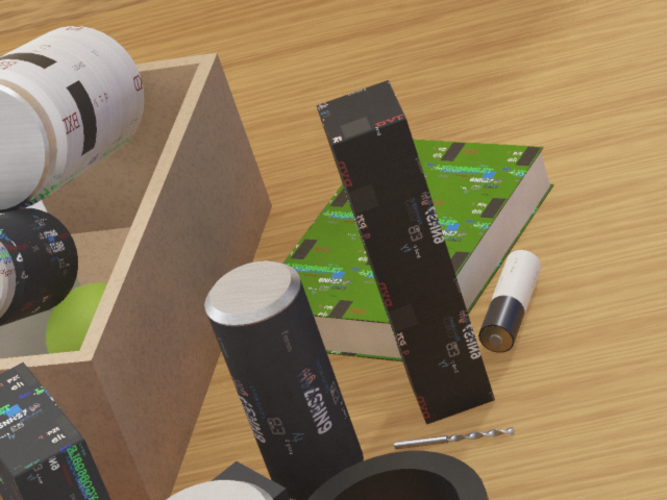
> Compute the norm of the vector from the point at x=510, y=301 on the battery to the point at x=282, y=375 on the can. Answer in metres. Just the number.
0.18
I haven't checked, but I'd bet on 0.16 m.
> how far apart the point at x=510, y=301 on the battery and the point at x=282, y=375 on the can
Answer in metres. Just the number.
0.18
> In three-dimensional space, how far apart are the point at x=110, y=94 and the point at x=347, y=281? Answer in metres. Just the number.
0.19
